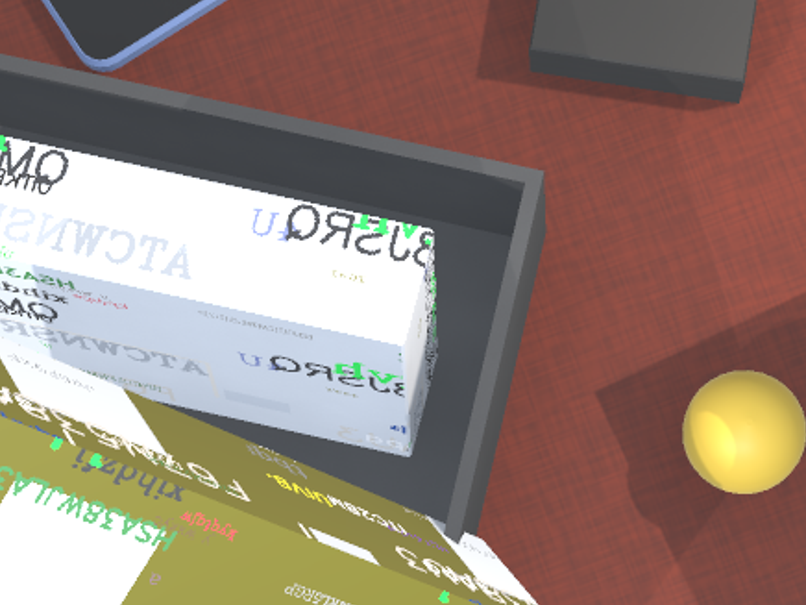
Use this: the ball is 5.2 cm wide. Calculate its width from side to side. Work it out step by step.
Physical size = 5.2 cm (from the question)
No estimate is needed, so the answer is 5.2 cm.
